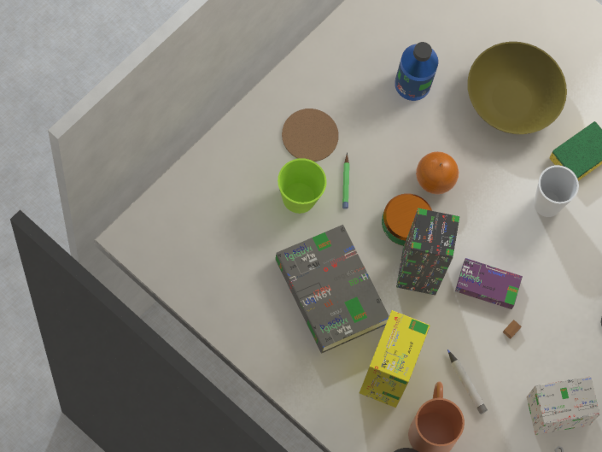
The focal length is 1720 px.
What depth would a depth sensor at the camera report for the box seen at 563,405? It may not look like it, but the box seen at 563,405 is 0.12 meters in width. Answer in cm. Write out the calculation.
Real size ~ 12.0 cm (as stated)
Endpoints: (530, 411), (595, 399)
Apparent size = sqrt((595 - 530)**2 + (411 - 399)**2) = 66 px
Distance = focal length * real size / apparent size = 1720 * 12.0 / 66 = 312.7 cm
